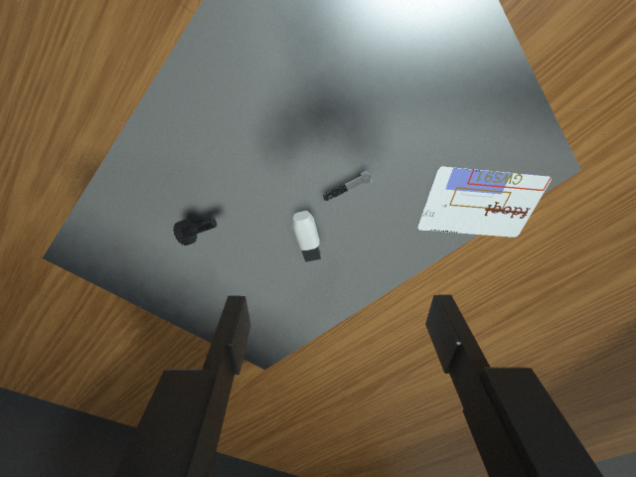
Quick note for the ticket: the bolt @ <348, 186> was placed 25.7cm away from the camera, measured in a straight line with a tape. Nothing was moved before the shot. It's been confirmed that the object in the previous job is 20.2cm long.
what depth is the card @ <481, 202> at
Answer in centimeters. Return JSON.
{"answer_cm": 27.7}
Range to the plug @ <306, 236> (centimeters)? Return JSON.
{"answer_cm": 27.1}
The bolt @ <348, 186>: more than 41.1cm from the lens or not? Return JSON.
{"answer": false}
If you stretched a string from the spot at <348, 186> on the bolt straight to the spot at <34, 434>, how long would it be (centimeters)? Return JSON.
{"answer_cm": 62.9}
